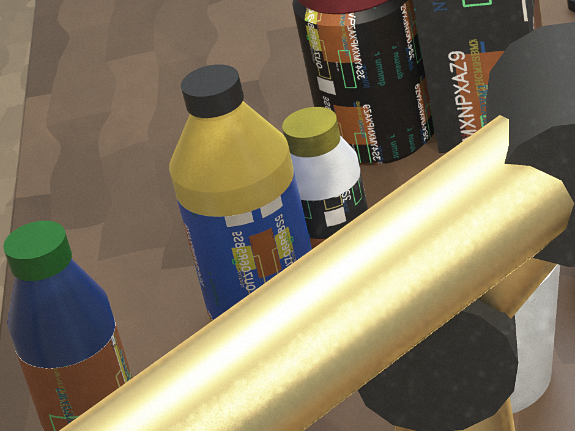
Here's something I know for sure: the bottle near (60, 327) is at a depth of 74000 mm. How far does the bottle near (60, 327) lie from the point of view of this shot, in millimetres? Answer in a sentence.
It looks closer to 927 mm, so I'd double-check that 74000 mm.

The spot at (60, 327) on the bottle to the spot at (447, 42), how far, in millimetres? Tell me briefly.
My estimate is 323 mm.

